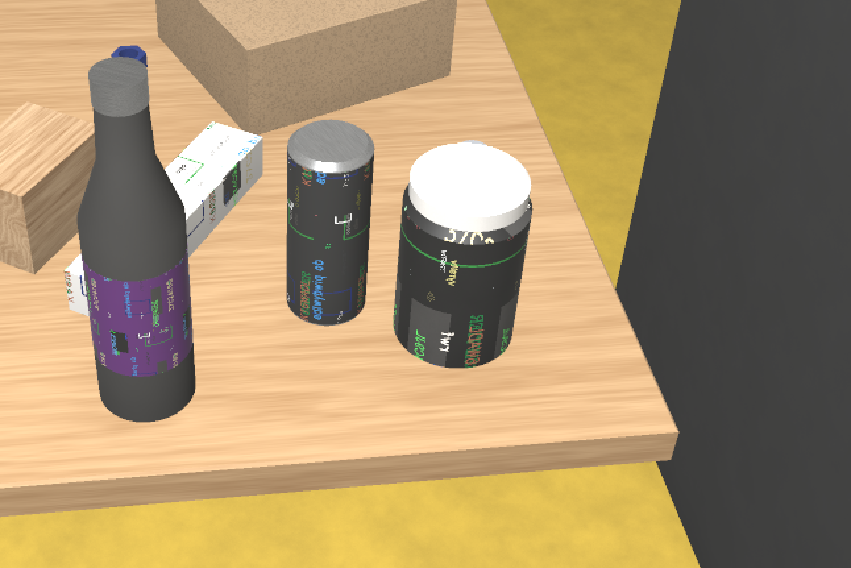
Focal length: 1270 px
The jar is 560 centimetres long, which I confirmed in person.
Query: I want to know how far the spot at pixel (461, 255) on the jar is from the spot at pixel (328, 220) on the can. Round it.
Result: 9 centimetres
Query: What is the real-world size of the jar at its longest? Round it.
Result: That 560 centimetres doesn't fit this picture. I'd estimate 14 centimetres.
